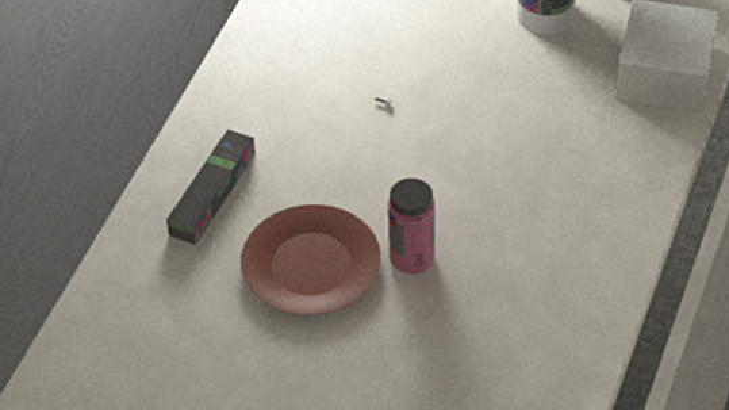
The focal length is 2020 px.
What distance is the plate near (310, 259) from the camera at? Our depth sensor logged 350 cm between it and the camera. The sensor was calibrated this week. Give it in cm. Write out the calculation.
Depth ≈ 350.0 cm (from the question)
No estimate is needed, so the answer is 350.0 cm.
